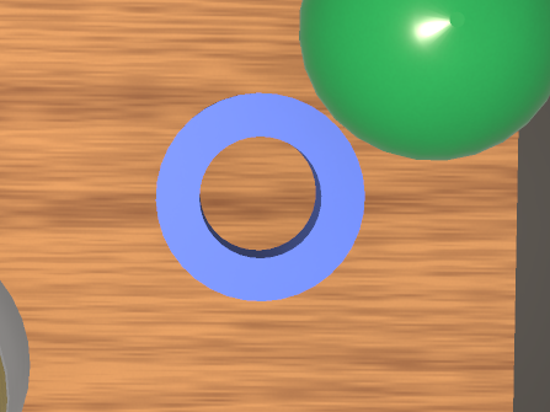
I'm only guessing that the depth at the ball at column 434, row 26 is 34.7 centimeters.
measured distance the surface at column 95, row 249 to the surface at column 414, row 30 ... 11.7 centimeters
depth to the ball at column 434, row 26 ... 30.6 centimeters
